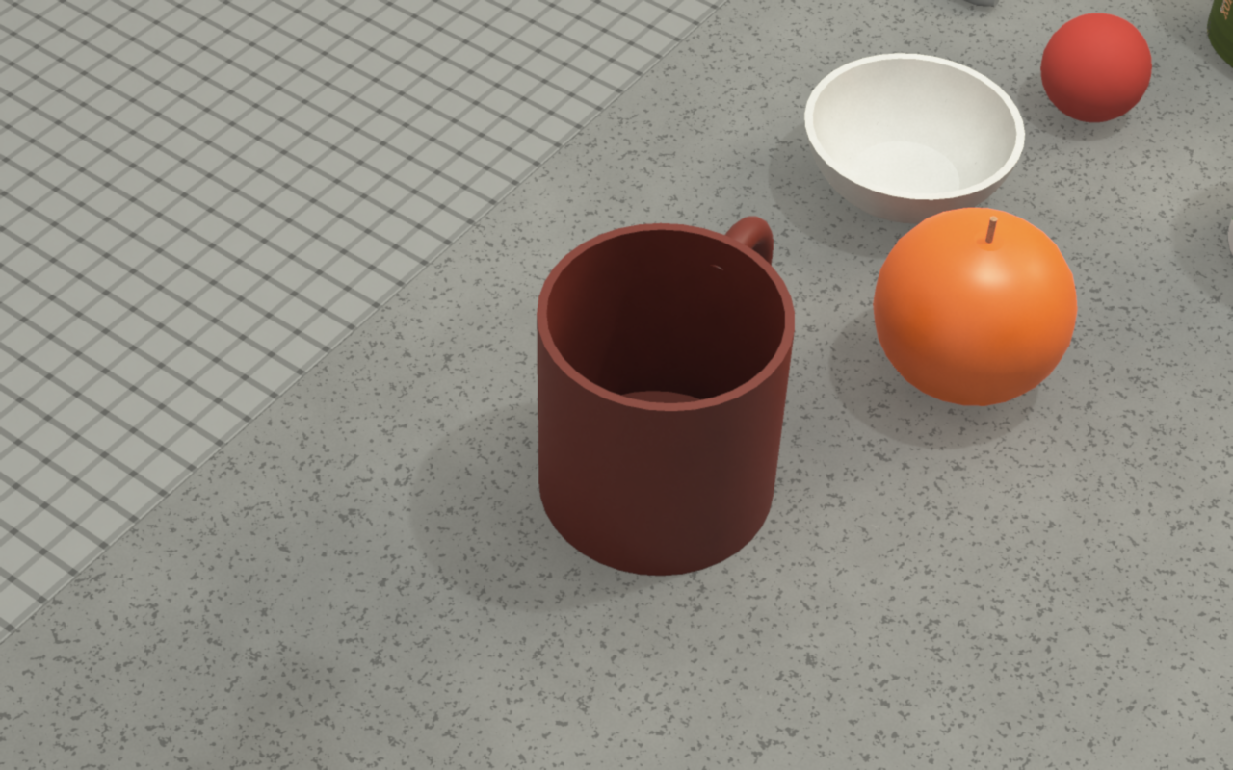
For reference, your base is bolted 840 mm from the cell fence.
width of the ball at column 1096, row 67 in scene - 42 mm
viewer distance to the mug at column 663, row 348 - 696 mm
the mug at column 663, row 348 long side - 113 mm
